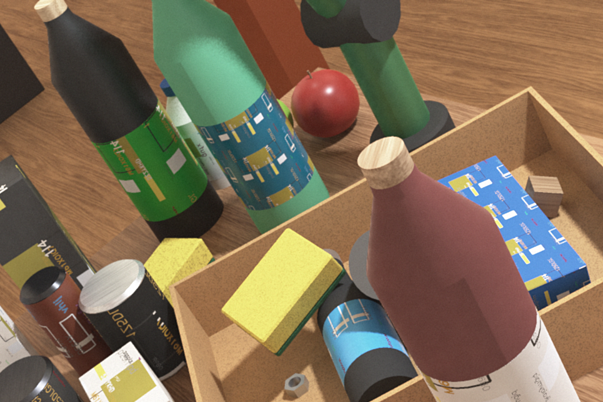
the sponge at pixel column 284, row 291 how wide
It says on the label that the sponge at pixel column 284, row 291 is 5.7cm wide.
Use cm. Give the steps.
True size = 5.7 cm (as stated)
No estimate is needed, so the answer is 5.7 cm.
